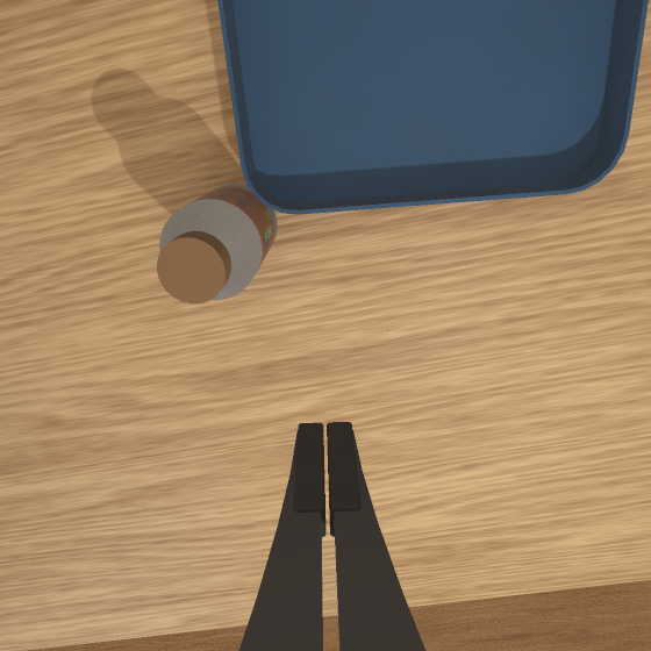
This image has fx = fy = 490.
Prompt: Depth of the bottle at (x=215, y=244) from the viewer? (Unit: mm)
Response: 215 mm

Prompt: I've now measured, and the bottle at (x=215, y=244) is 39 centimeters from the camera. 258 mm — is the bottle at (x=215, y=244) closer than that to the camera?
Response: No

